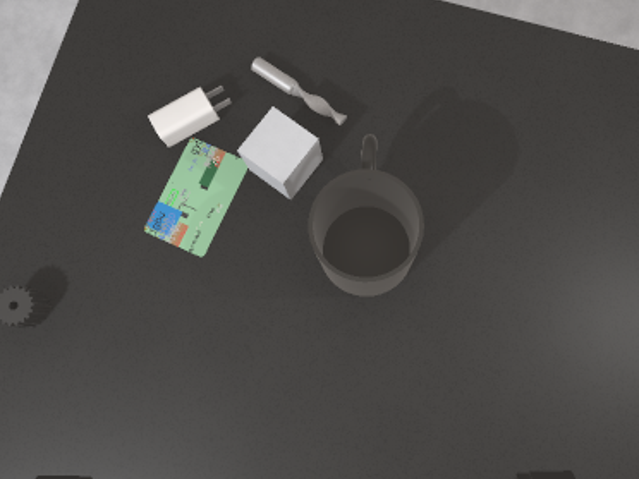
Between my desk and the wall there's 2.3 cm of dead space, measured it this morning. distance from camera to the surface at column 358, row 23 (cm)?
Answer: roughly 48 cm
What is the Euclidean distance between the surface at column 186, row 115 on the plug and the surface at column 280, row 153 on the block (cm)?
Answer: roughly 9 cm
